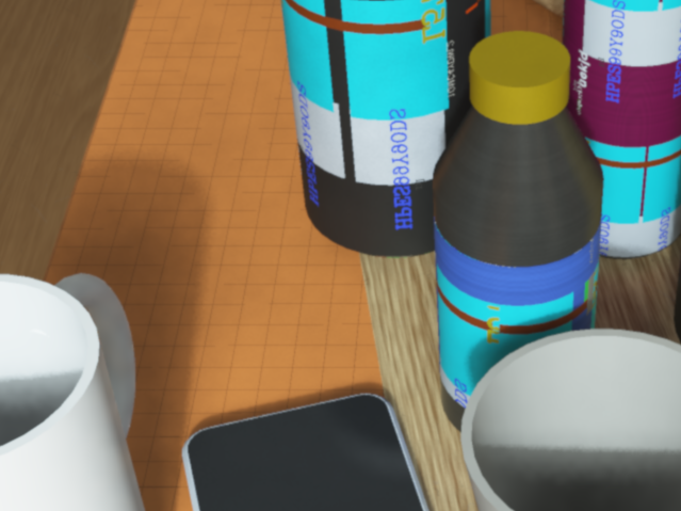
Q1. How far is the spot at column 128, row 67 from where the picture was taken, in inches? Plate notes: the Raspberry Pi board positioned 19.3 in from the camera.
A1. 27.6 in

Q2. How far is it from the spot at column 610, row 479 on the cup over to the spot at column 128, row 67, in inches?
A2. 13.6 in

